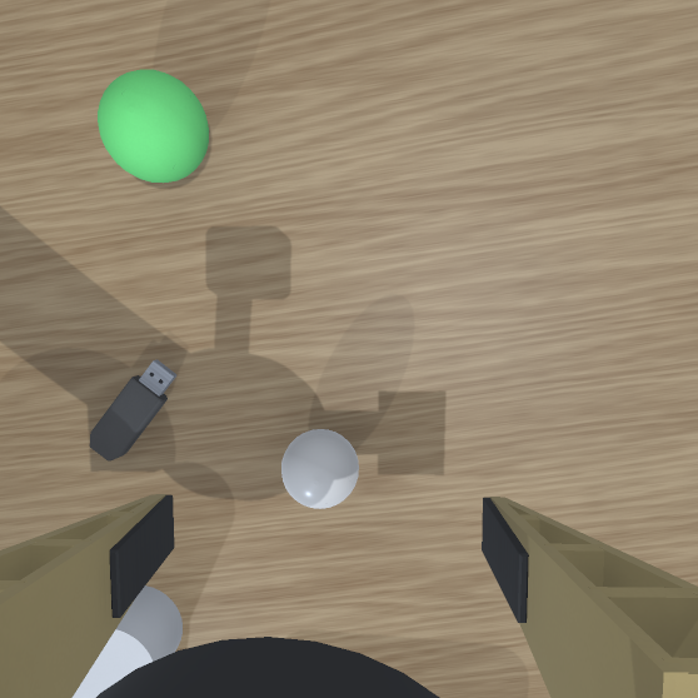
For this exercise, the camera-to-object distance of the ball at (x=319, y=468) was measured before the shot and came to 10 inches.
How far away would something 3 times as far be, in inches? 30 inches
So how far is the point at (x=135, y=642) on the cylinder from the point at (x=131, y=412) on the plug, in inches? approx. 4.8 inches
